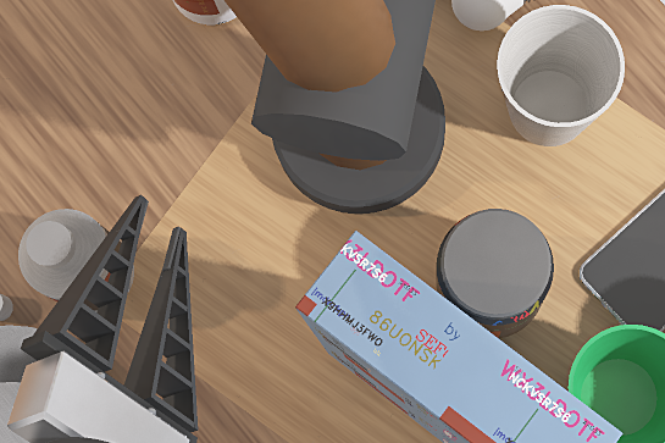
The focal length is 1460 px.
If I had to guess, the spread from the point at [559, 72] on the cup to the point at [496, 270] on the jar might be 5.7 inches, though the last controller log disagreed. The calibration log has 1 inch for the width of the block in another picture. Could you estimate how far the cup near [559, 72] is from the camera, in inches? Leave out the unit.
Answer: 43.8
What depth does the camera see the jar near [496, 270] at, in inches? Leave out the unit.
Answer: 38.5
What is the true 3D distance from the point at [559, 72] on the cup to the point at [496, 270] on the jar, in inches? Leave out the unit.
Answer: 8.2
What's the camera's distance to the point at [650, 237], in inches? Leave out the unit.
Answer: 42.5
